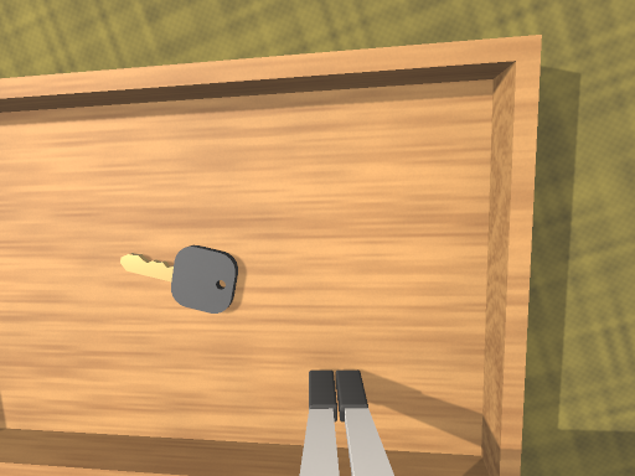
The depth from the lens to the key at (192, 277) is 15.2 centimeters.
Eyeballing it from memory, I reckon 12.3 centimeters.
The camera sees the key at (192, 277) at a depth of 15.2 centimeters.
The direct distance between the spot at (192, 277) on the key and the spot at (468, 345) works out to 11.2 centimeters.
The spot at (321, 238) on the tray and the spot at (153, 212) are 7 centimeters apart.
